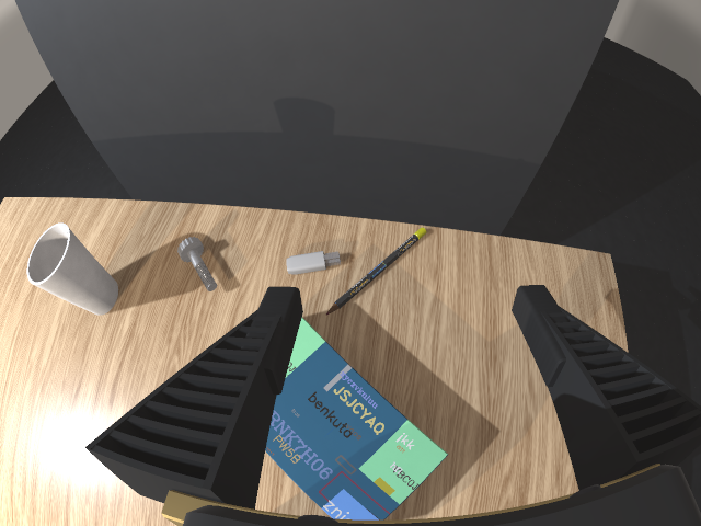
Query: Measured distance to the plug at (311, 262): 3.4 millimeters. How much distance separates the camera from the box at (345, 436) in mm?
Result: 219 millimeters.
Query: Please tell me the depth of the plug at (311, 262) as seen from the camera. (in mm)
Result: 3.4 millimeters can't be right. It looks like about 325 millimeters.
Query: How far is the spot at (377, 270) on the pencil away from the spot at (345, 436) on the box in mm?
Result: 161 millimeters.
